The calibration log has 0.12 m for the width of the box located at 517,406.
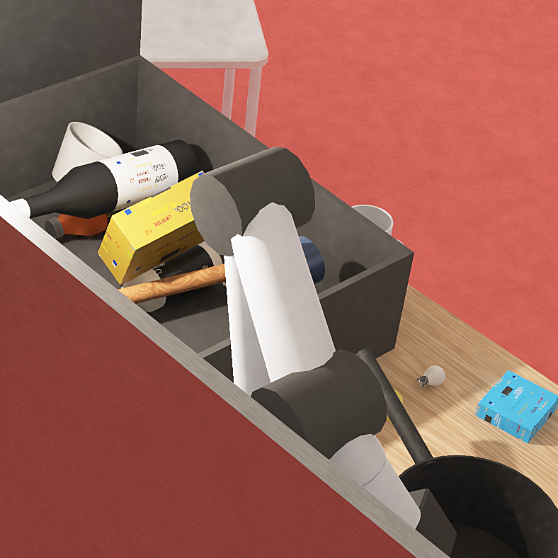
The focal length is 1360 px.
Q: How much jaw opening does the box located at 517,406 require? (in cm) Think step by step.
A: True size ≈ 12.0 cm (your figure)
Answer: 12.0 cm
